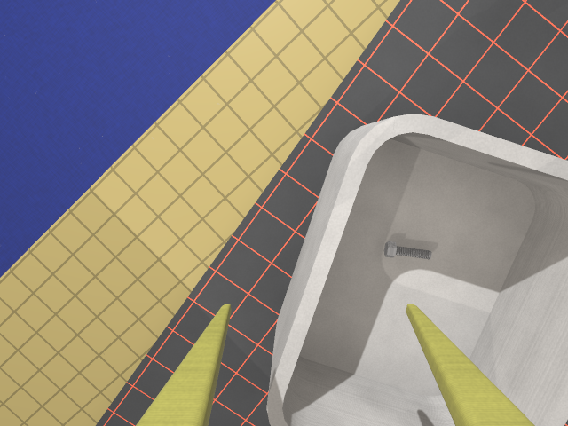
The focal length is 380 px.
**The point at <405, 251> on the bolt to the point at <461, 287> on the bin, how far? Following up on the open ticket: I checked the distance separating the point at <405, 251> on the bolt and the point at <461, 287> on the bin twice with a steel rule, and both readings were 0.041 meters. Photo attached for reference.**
Based on your figure, 0.041 meters.

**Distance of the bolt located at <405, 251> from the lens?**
Depth: 0.199 meters.

